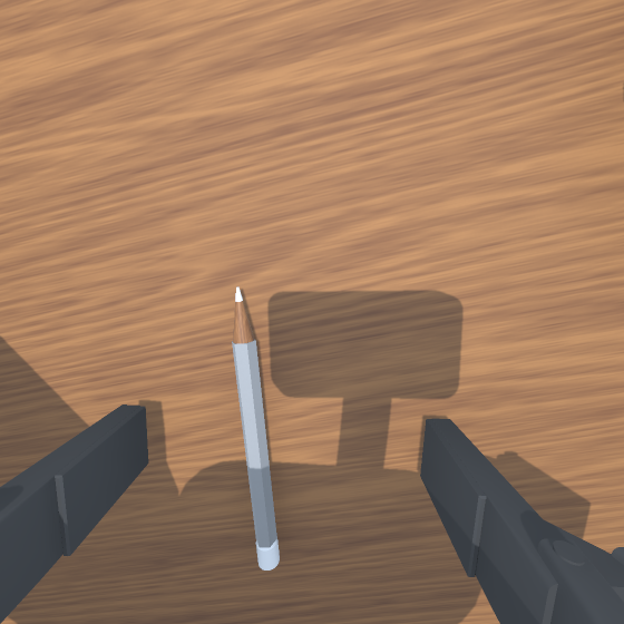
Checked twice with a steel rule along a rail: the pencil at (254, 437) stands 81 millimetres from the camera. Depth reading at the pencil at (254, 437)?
81 millimetres
